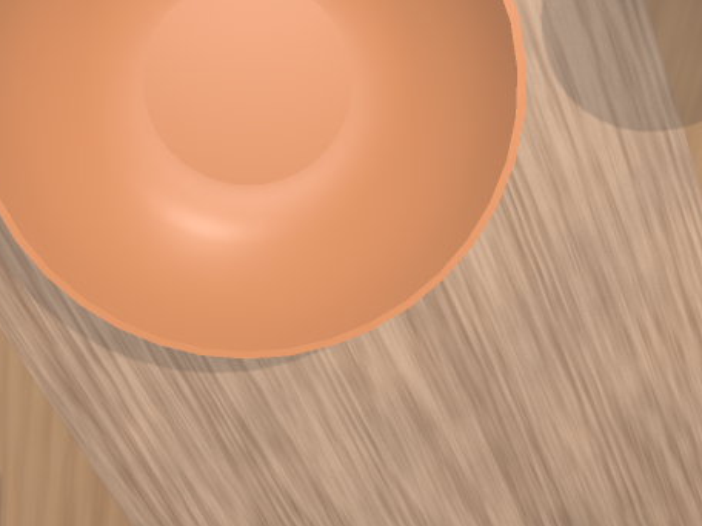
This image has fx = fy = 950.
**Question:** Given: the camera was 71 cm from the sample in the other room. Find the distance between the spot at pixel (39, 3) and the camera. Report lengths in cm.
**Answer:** 30.9 cm

